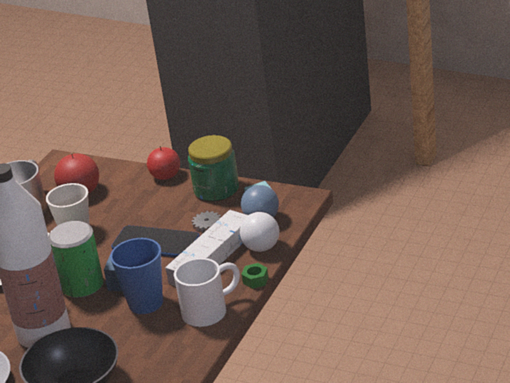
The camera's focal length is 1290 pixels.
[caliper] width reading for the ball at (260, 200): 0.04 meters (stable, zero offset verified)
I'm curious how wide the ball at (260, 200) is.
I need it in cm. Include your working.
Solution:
Physical span: about 4.0 cm (your figure)
Answer: 4.0 cm
